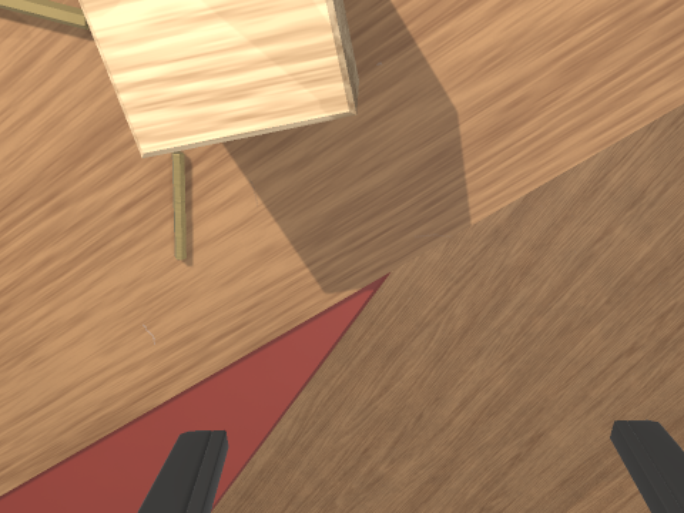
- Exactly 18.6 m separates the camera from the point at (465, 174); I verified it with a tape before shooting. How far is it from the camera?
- It looks closer to 18.6 cm, so I'd double-check that 18.6 m.
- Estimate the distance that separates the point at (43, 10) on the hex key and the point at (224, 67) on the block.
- Roughly 8.1 cm.
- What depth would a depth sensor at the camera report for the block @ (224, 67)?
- Roughly 12.2 cm.
